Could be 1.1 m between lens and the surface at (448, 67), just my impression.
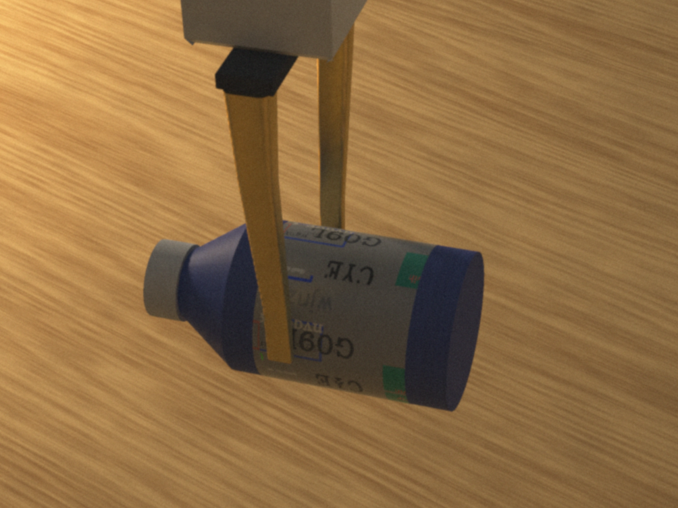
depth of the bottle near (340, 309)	0.561 m
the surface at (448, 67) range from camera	1.397 m
